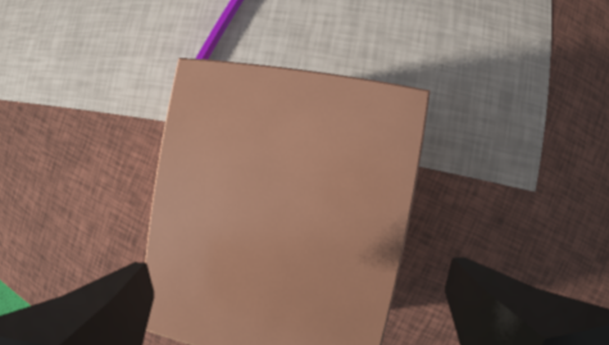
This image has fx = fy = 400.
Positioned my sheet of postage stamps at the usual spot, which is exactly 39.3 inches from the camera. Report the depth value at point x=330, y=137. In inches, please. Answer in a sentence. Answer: The depth at point x=330, y=137 is 4.7 inches.
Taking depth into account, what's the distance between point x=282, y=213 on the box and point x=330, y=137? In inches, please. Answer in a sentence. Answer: Taking depth into account, point x=282, y=213 on the box and point x=330, y=137 are 1.1 inches apart.
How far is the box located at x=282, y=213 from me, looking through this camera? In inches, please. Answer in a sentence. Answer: In camera coordinates, the box located at x=282, y=213 has a depth of 4.7 inches.
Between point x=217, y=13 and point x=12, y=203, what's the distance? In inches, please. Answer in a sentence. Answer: In the real scene, point x=217, y=13 and point x=12, y=203 are separated by 7.6 inches, point to point.
